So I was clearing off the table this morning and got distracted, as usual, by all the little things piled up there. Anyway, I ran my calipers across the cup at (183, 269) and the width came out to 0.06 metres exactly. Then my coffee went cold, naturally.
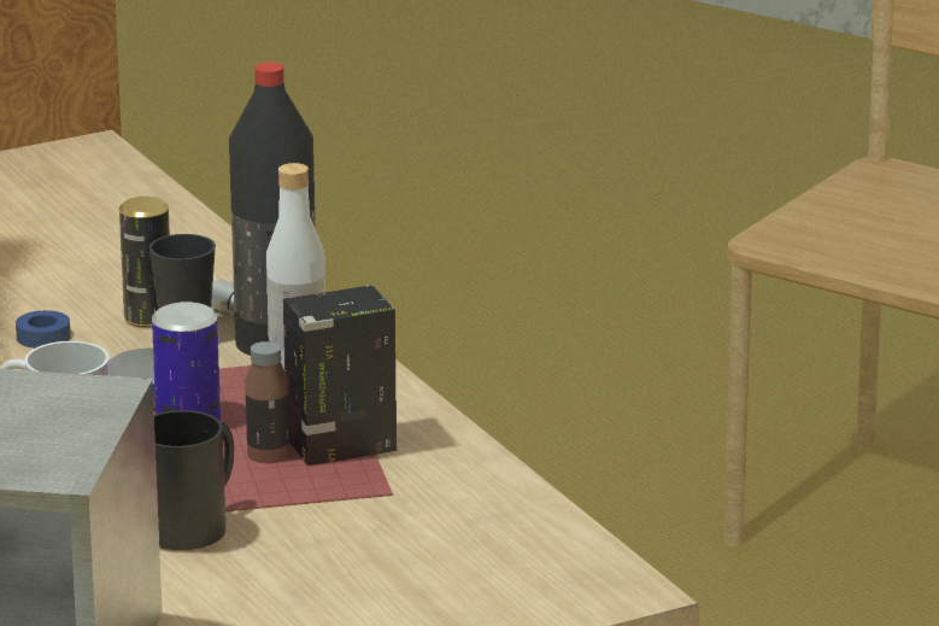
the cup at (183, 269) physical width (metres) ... 0.06
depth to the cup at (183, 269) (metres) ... 4.02
